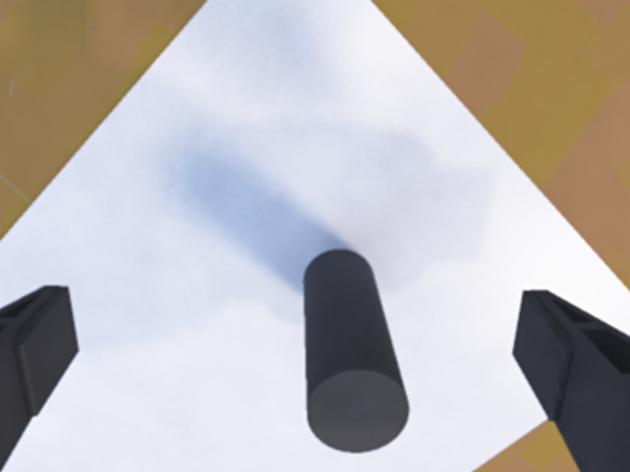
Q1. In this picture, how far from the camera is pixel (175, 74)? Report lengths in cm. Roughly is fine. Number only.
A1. 19

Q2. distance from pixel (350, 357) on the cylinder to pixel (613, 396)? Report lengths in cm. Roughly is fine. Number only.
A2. 6

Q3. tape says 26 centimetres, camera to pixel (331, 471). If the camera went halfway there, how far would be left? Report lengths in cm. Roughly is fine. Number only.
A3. 13

